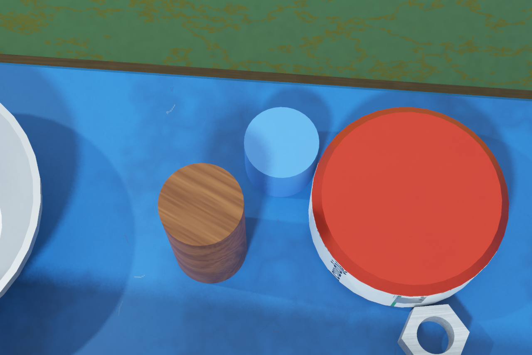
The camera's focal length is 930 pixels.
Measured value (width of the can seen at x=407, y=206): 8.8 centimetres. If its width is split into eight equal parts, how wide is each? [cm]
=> 1.1 centimetres
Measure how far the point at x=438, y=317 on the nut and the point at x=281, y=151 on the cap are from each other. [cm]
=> 10 centimetres
